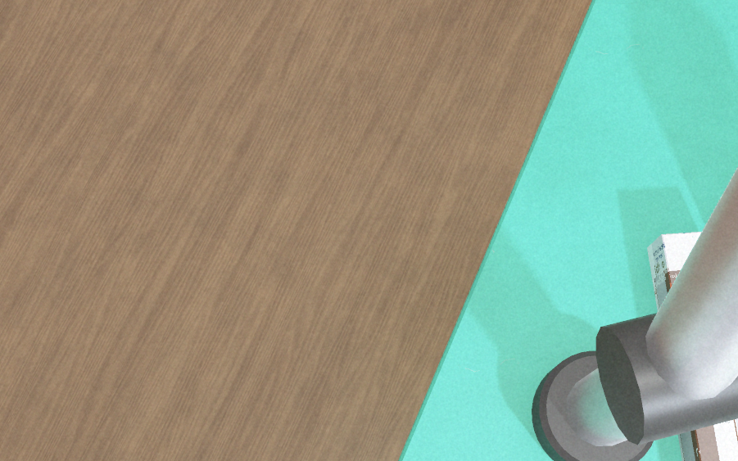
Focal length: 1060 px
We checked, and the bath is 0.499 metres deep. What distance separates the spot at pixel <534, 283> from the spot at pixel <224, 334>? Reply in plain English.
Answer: 0.918 metres or so.
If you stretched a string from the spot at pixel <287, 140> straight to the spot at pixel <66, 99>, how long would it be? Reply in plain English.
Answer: 0.357 metres or so.
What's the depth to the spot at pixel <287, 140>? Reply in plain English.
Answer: Approximately 1.697 metres.
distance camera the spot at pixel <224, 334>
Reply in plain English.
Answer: Around 1.604 metres.
